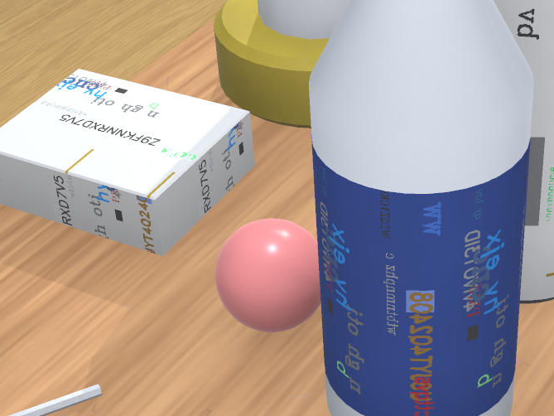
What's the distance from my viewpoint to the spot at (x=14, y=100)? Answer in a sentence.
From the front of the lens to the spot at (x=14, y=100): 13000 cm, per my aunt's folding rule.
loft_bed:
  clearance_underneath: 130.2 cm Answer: 13000 cm can't be right. It looks like about 211.3 cm.
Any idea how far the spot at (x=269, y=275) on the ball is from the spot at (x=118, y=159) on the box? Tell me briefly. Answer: About 10.2 cm.
